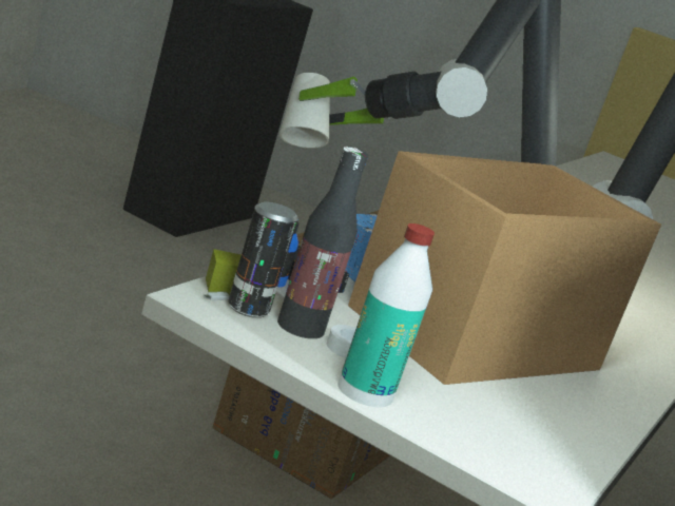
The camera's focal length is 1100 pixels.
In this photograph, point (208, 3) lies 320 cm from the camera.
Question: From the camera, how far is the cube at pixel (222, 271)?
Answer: 122.1 cm.

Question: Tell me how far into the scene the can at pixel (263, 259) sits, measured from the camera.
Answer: The camera is 117.2 cm from the can at pixel (263, 259).

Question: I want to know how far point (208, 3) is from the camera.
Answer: Based on your figure, 320 cm.

